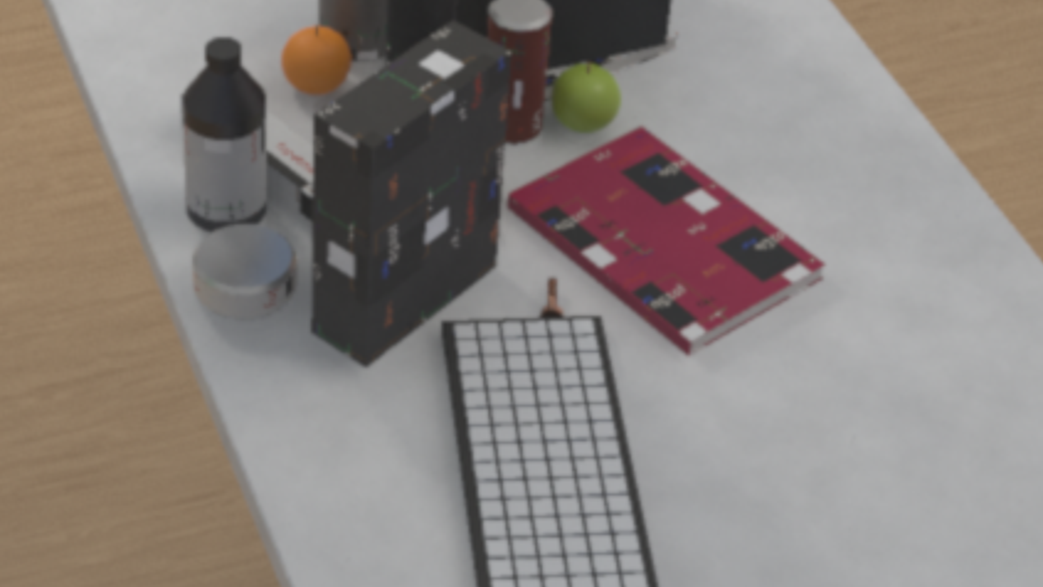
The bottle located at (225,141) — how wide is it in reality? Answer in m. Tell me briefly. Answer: Roughly 0.07 m.
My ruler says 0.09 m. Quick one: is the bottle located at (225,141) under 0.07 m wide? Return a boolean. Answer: false
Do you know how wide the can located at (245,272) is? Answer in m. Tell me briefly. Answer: 0.11 m wide.
